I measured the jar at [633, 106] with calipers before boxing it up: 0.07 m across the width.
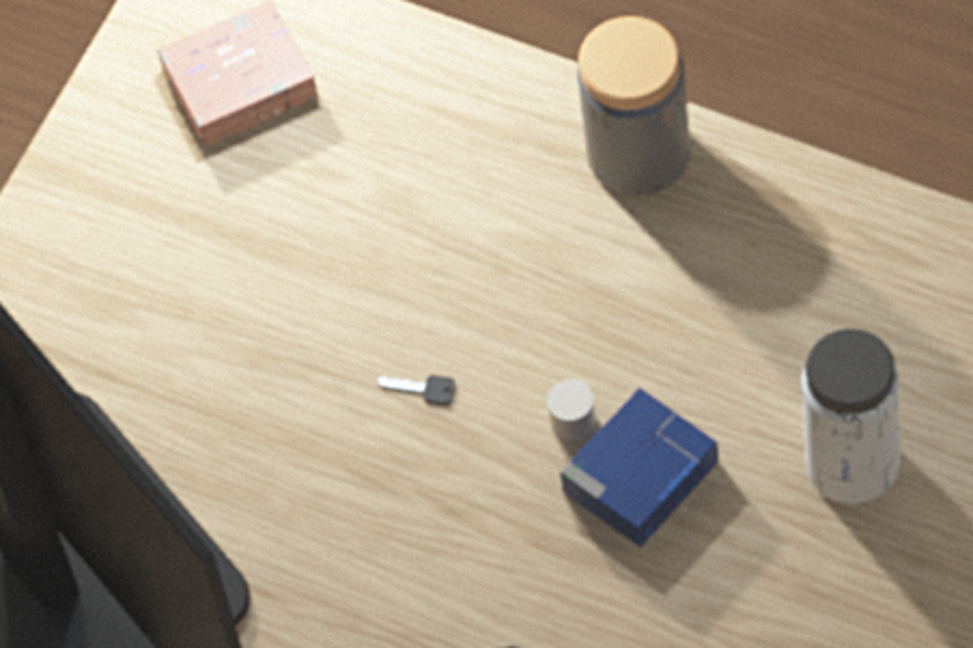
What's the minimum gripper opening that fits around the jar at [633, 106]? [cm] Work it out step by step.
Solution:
Physical span = 7.0 cm (your figure)
Answer: 7.0 cm
